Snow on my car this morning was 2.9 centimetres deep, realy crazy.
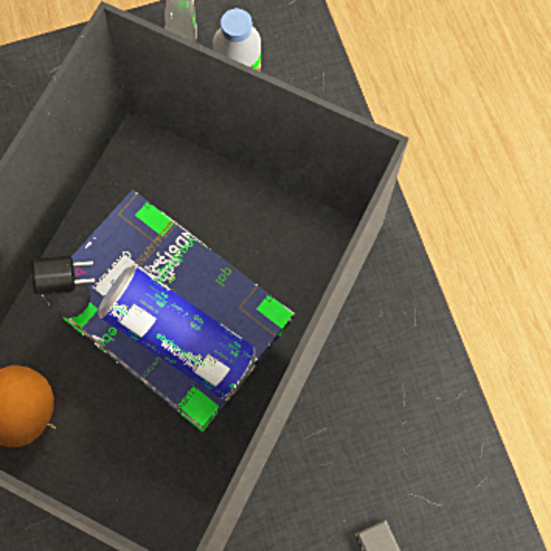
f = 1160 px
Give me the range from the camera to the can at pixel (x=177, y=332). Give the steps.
Actual size ≈ 13.8 cm
Endpoints: (110, 287), (246, 377)
Apparent size = sqrt((246 - 110)^2 + (377 - 287)^2) = 163 px
Distance = focal length * actual size / apparent size = 1160 * 13.8 / 163 = 98.2 cm
